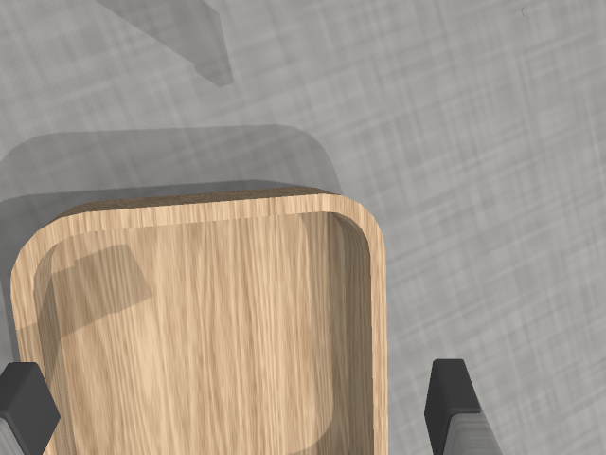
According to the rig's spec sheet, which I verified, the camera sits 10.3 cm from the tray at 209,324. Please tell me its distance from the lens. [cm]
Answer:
10.3
